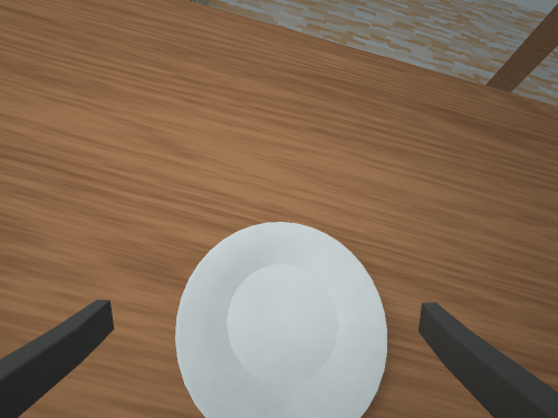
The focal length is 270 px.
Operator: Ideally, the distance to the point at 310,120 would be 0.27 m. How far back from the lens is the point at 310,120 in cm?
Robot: 36 cm
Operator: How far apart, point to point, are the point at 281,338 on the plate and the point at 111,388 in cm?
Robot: 12.3 cm
